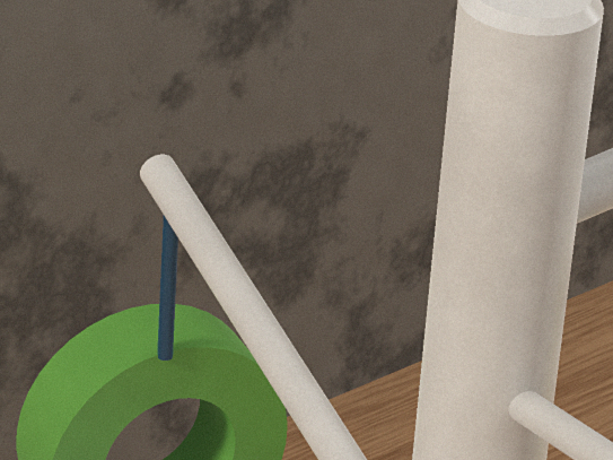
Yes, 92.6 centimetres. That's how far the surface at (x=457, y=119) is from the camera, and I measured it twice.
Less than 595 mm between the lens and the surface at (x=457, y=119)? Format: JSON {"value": false}
